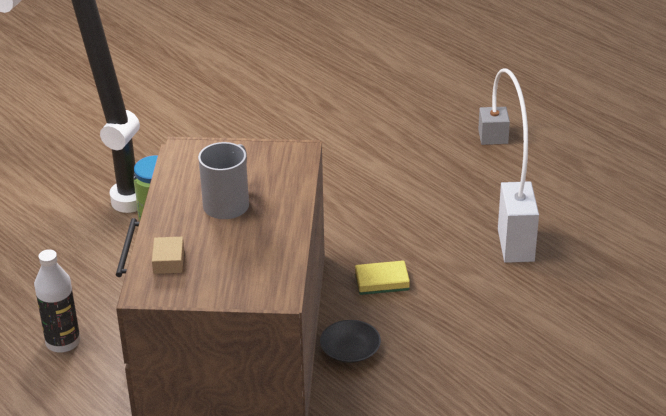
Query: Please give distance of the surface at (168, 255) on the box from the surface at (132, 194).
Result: Just about 0.59 metres.
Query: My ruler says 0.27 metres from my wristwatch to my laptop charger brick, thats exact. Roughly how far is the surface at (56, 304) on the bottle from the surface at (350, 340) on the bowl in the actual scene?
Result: Around 0.53 metres, point to point.
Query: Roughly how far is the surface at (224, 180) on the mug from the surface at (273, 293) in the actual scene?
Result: 0.22 metres
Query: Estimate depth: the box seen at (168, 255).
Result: About 2.3 metres.
